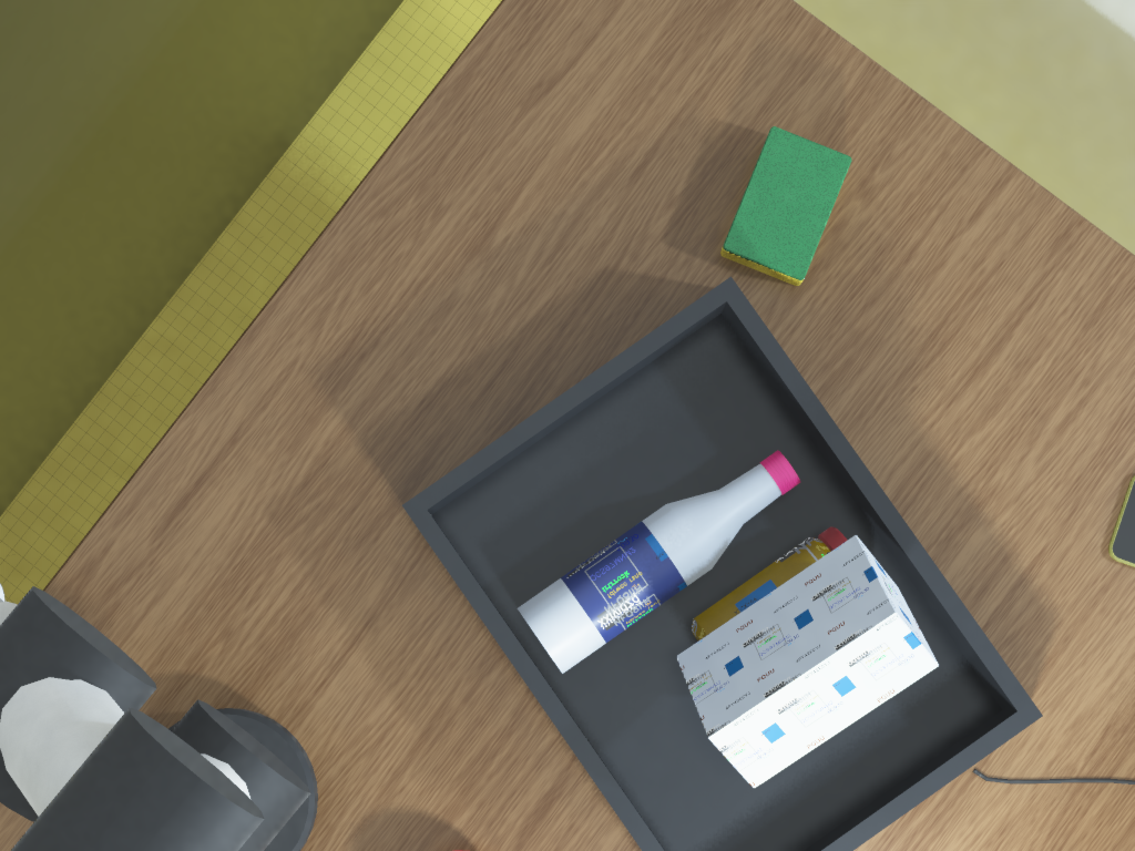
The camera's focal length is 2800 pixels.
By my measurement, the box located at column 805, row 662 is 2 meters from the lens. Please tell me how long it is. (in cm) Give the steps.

Depth: about 200.0 cm (from the question)
Edges: (705, 727), (903, 596)
Size in the image = sqrt((903 - 705)^2 + (727 - 596)^2) = 237 px
Actual size = depth * size in the image / focal length = 200.0 * 237 / 2800 = 16.9 cm
